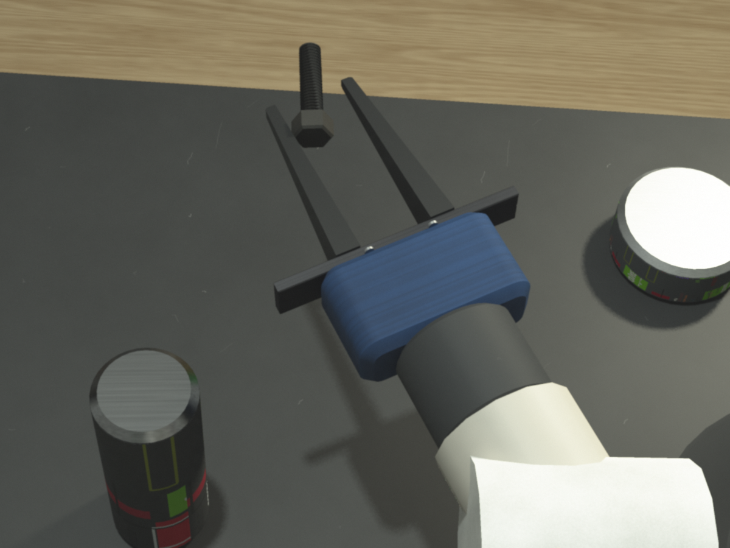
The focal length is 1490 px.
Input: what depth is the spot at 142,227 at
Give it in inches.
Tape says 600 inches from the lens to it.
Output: About 36.8 inches, going by the photo. Is 600 inches a typo?
